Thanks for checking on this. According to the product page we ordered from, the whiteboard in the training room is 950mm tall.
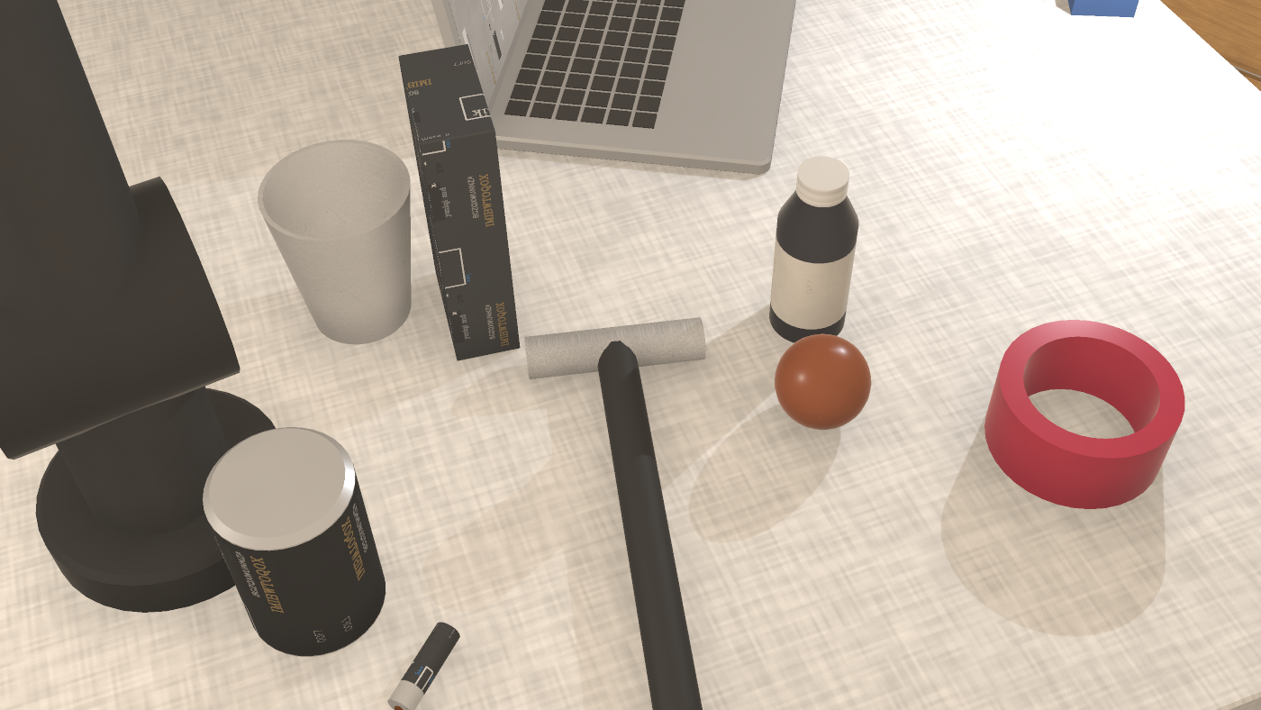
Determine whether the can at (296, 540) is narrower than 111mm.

yes

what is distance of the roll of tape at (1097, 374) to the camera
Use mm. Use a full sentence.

The roll of tape at (1097, 374) is at a depth of 831mm.

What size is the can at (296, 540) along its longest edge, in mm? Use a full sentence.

The overall length of the can at (296, 540) works out to 125mm.

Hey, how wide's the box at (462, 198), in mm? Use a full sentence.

The box at (462, 198) measures 44mm across.

